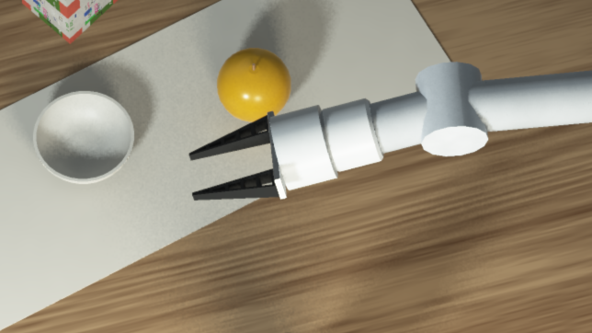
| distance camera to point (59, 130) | 4.3m |
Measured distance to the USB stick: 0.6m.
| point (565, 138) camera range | 4.3m |
